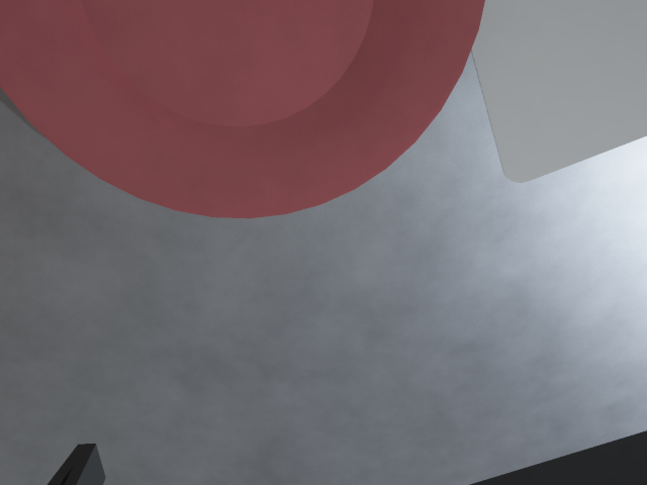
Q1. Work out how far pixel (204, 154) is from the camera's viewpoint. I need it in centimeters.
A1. 31.5 cm

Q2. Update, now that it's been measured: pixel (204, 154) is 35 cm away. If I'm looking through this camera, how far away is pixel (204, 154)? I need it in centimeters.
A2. 35 cm

